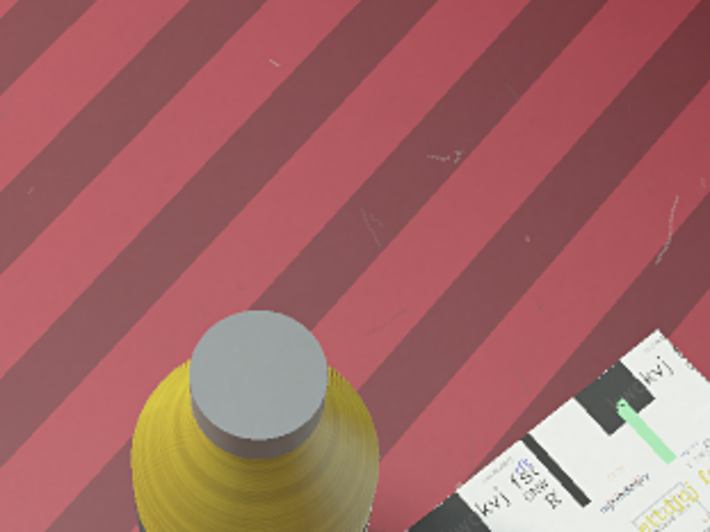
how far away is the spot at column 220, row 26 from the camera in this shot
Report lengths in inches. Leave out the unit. 27.2
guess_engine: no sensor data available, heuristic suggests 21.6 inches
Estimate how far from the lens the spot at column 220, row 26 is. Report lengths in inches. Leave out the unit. 27.2
